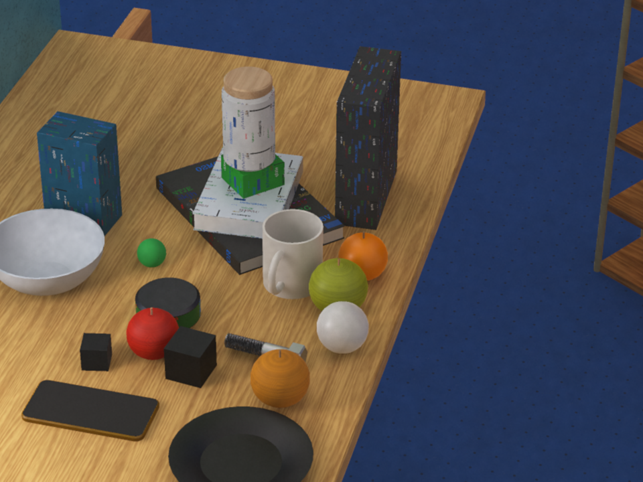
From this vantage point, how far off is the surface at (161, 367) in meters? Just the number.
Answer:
2.36
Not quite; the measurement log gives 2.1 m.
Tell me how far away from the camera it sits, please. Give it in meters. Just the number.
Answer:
2.1
